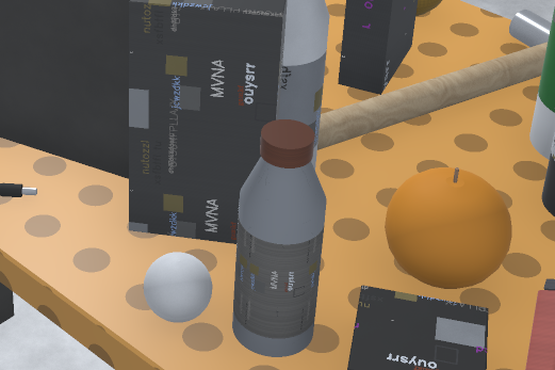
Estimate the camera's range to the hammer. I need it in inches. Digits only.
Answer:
37.3
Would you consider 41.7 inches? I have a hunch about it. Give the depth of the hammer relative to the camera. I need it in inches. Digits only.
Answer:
37.3
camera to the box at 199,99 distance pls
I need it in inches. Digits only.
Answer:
30.3
